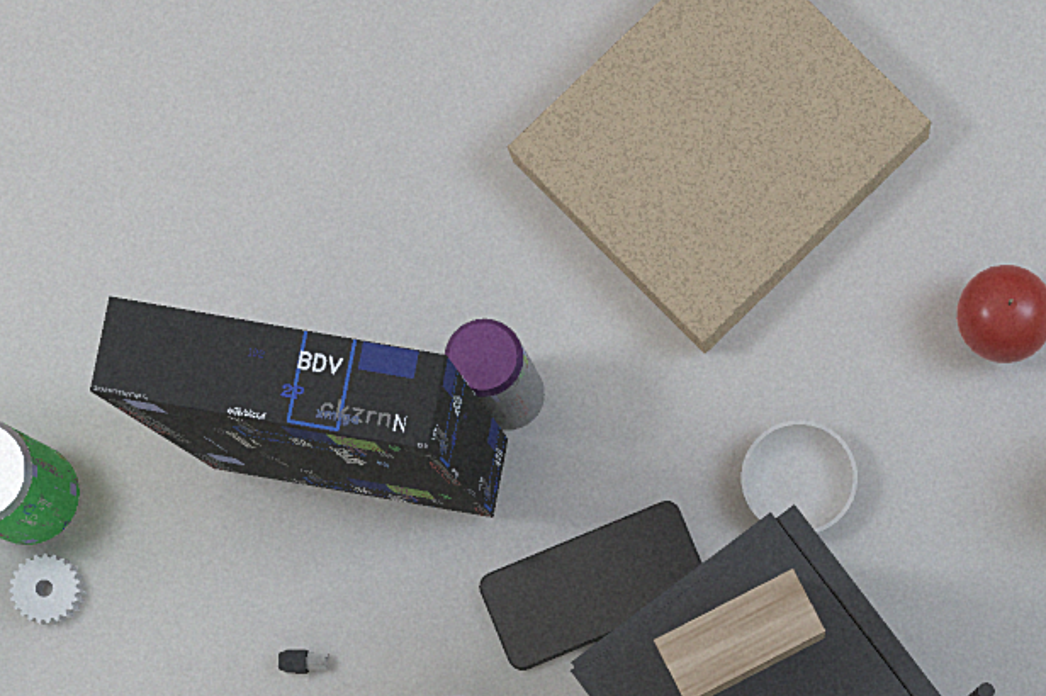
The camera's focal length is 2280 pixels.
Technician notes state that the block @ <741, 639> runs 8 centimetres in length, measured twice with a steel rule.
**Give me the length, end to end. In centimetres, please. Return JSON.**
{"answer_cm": 8}

